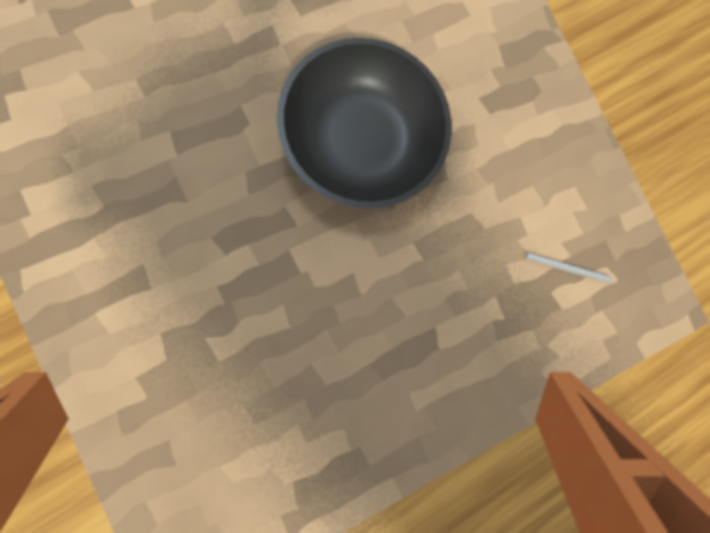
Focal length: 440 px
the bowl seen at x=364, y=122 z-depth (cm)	21.9
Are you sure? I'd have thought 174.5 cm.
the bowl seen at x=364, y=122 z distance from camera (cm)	21.9
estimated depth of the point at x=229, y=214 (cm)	21
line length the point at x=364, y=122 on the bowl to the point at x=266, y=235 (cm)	7.4
